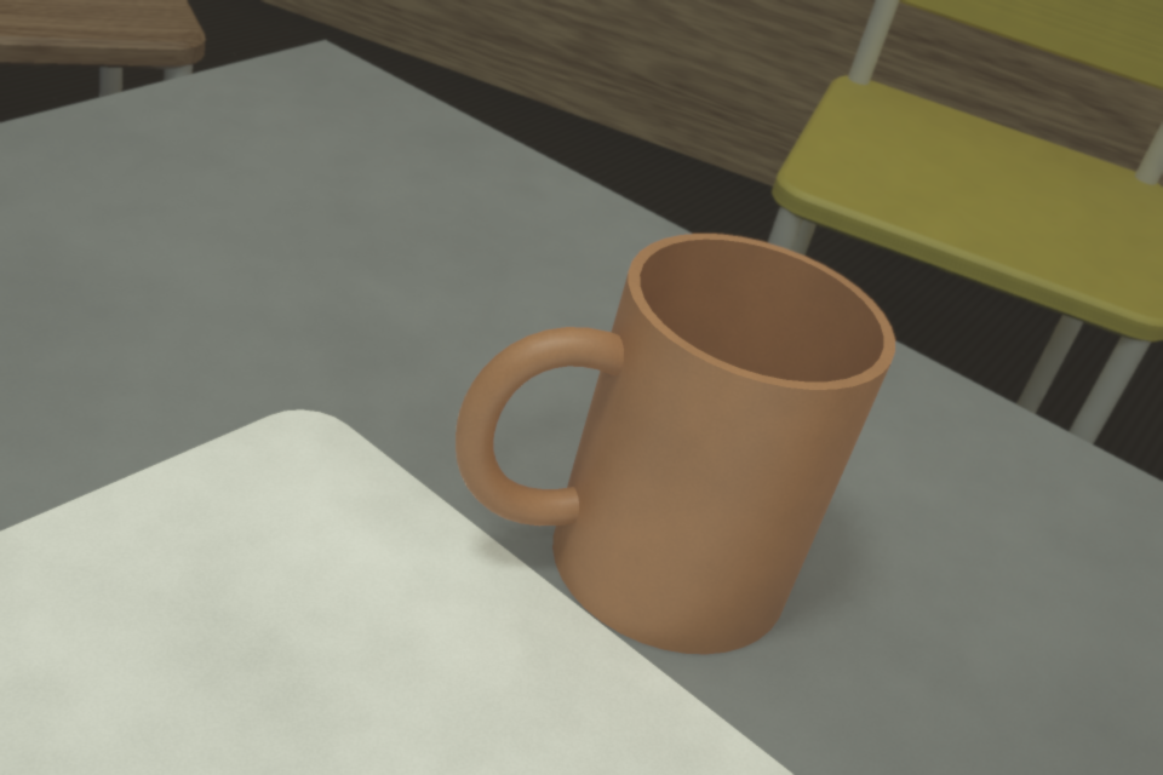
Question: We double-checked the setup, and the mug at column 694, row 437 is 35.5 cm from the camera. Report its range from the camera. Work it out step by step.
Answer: Distance from the camera = 35.5 cm (your figure)
There's nothing to calculate: the depth is 35.5 cm.
